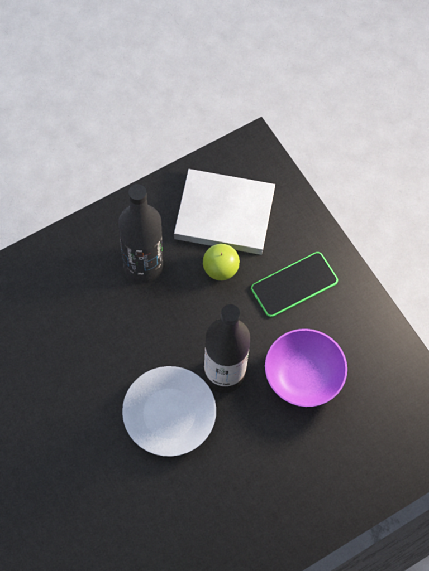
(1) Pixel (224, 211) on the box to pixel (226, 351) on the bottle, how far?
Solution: 0.39 m
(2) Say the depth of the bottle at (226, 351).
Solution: 1.93 m
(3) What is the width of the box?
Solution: 0.17 m
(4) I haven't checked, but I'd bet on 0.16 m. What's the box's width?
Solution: 0.17 m
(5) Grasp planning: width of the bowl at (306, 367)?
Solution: 0.15 m
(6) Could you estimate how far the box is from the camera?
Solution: 2.23 m
